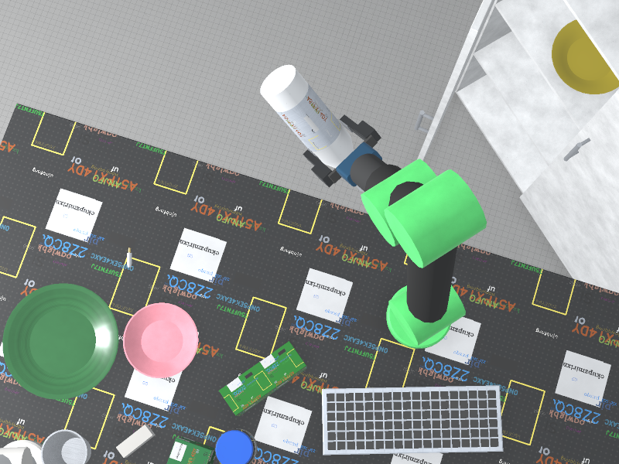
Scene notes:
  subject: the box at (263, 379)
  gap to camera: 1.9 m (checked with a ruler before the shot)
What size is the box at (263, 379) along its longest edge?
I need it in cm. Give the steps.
Depth = 190.0 cm (your figure)
Edges: (227, 404), (298, 354)
Size in pixels = sqrt((298 - 227)^2 + (404 - 354)^2) = 87 px
Focal length: about 1010 px
Actual size = depth * size in pixels / focal length = 190.0 * 87 / 1010 = 16.4 cm
